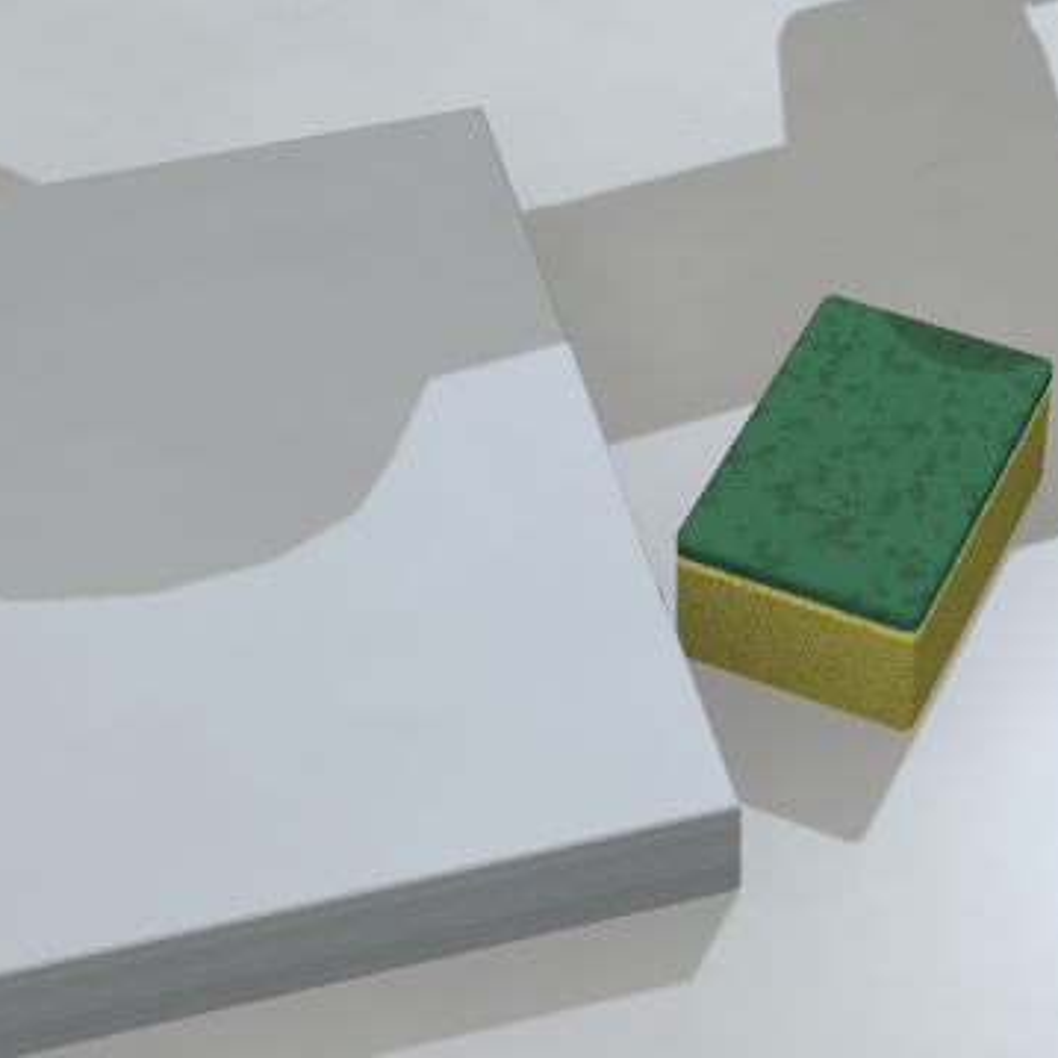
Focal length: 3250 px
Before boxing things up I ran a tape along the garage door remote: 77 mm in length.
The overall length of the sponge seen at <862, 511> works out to 97 mm.
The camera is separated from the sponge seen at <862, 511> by 738 mm.
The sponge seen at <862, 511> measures 67 mm across.
